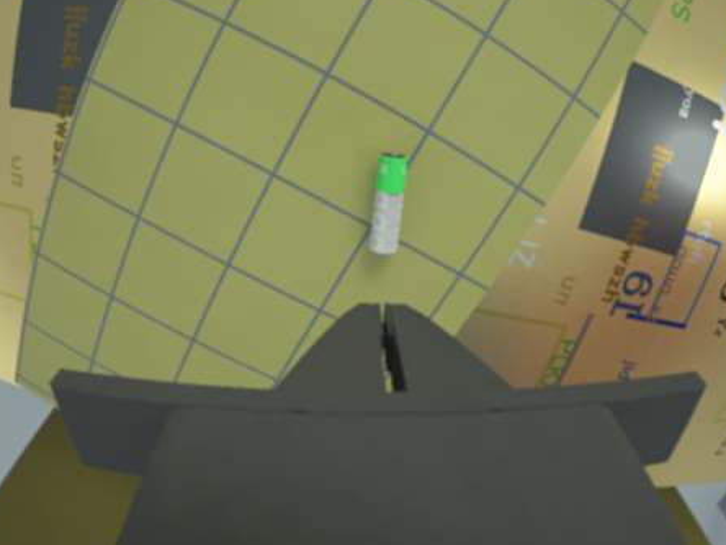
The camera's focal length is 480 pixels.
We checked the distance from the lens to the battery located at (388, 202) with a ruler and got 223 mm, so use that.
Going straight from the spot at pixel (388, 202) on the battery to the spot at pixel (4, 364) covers 301 mm.
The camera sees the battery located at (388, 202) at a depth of 223 mm.
